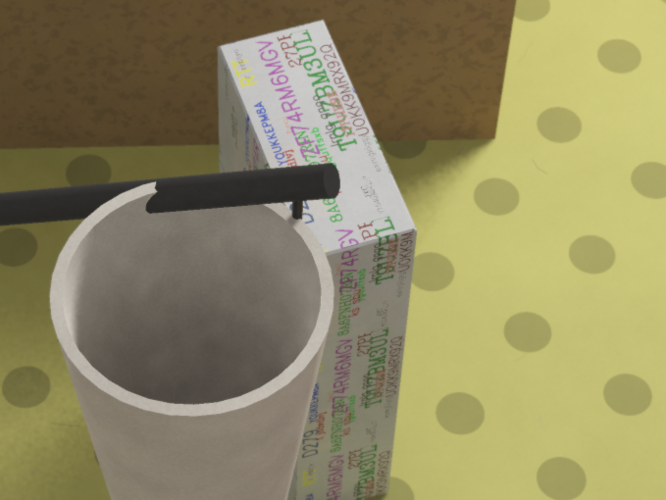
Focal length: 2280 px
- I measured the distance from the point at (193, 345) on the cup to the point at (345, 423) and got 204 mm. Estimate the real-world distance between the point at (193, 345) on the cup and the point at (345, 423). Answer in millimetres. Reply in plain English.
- It's 204 mm, as stated.
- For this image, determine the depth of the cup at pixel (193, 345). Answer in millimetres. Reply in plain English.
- 596 mm.
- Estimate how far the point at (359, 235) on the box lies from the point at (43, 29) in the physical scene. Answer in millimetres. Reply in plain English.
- Straight line: 220 mm.
